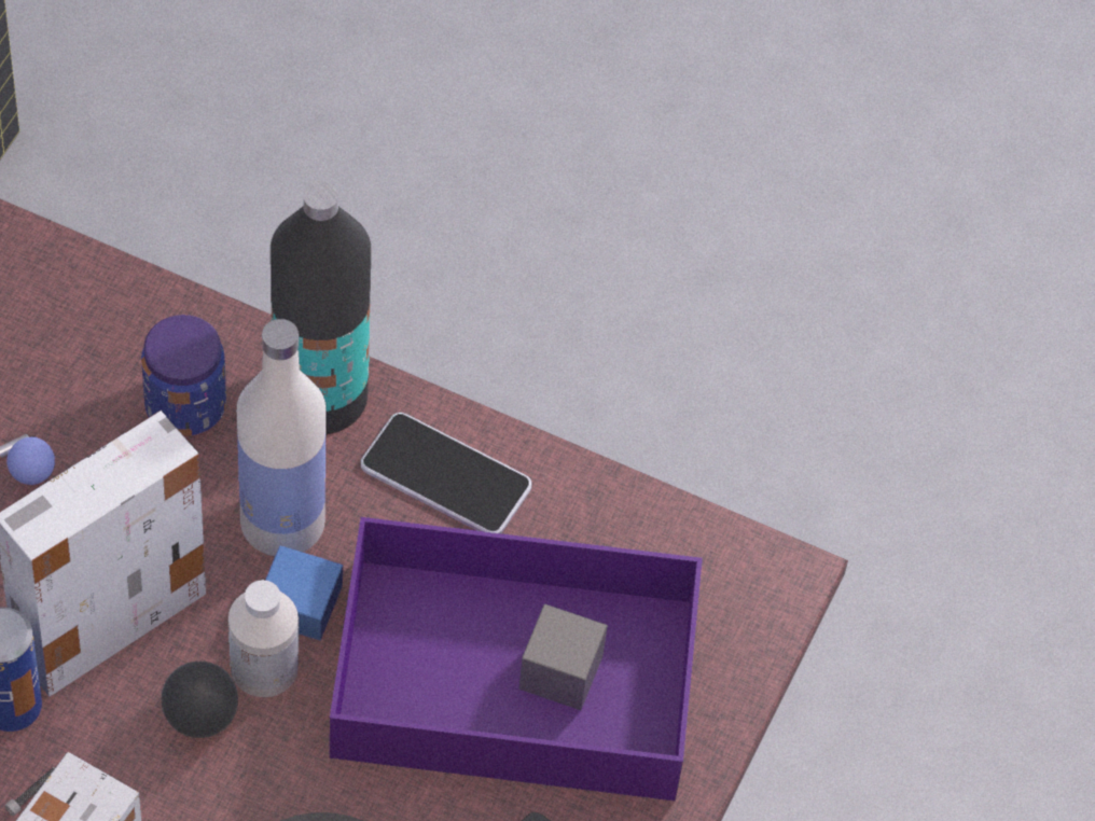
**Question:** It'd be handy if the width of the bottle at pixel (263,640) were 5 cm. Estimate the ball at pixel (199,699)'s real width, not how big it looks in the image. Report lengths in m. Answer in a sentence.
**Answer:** I'd estimate 0.07 meters.

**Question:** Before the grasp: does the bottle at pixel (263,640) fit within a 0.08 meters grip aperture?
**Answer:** yes

